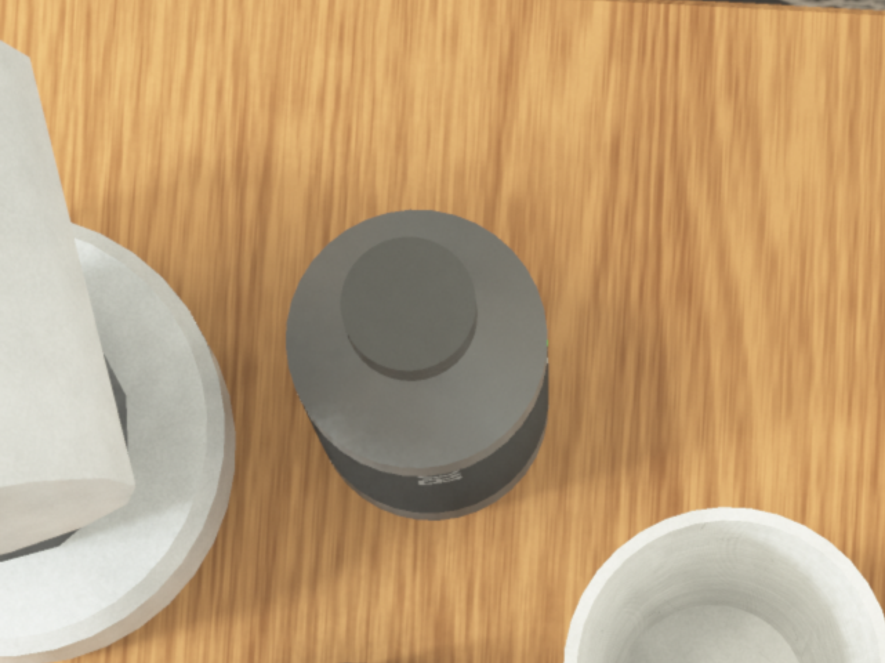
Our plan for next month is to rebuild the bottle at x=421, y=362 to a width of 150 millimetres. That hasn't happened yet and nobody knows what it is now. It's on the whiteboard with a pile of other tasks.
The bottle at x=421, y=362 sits 705 millimetres from the camera.
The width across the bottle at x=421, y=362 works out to 60 millimetres.
